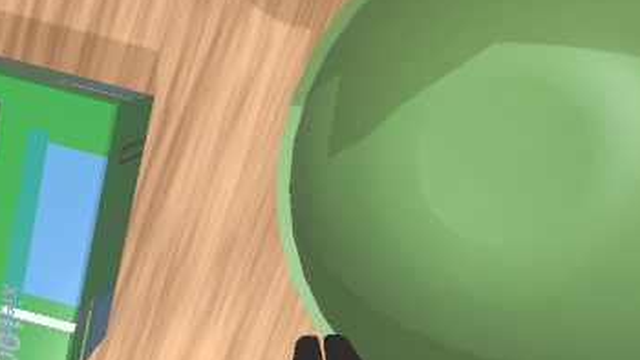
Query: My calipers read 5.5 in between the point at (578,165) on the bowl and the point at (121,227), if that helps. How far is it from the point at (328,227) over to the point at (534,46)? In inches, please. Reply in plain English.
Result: 3.1 in
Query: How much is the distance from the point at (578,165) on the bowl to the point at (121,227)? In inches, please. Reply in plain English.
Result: It comes to 5.5 in.
